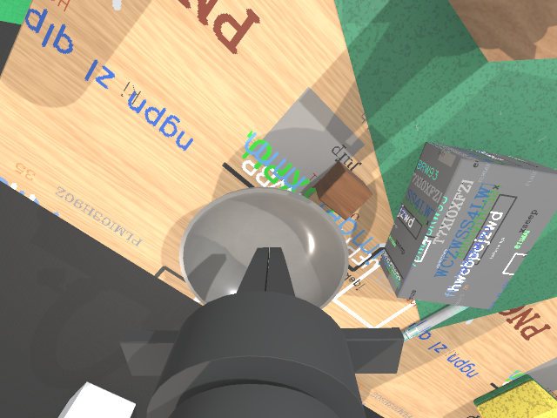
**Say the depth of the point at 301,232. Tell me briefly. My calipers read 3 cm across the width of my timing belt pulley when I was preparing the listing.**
It's about 23.4 cm away.

